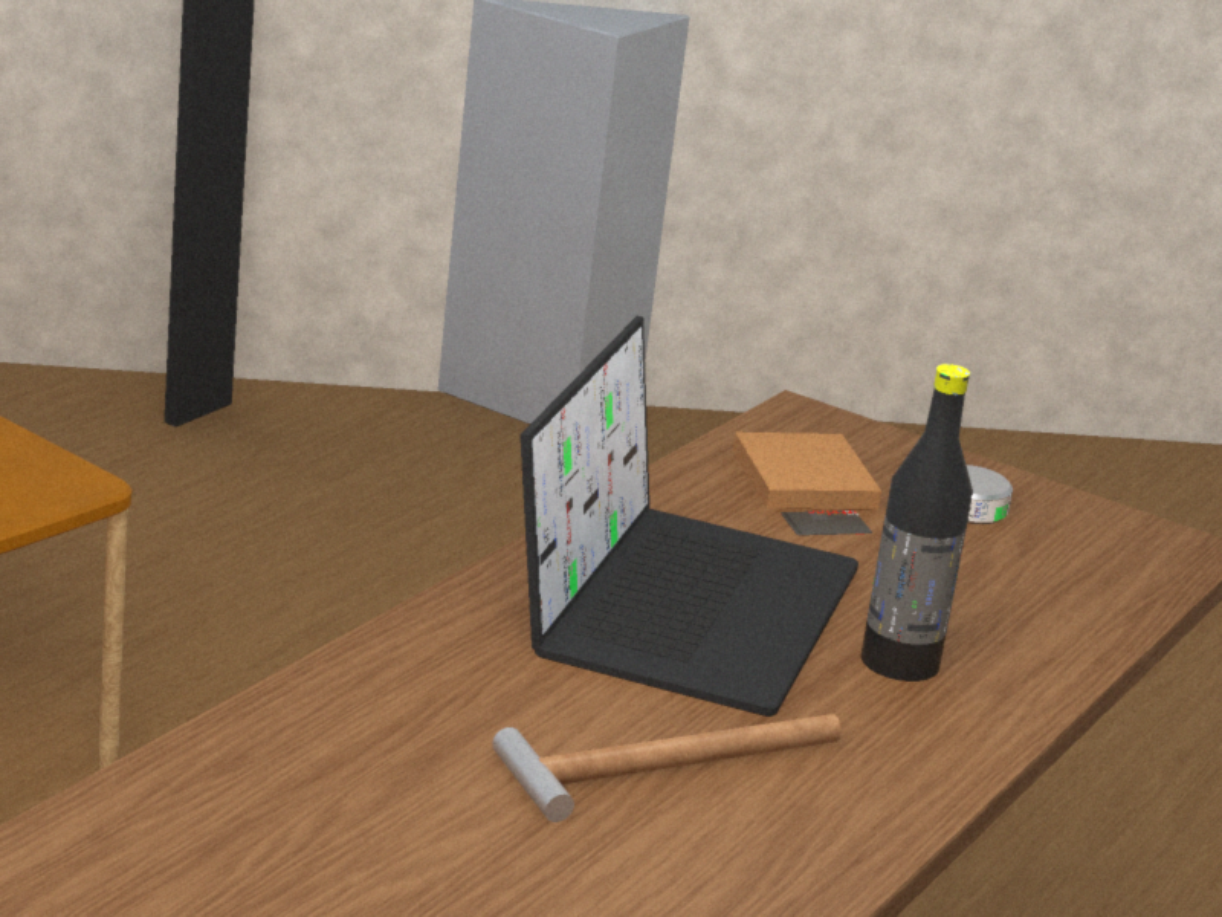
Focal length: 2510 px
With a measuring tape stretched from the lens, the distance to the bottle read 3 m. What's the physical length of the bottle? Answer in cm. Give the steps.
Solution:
Distance ≈ 300.0 cm (as stated)
Edges: (898, 678), (953, 365)
Span in the image = sqrt((953 - 898)^2 + (678 - 365)^2) = 318 px
True span = distance * span in the image / focal length = 300.0 * 318 / 2510 = 38.0 cm
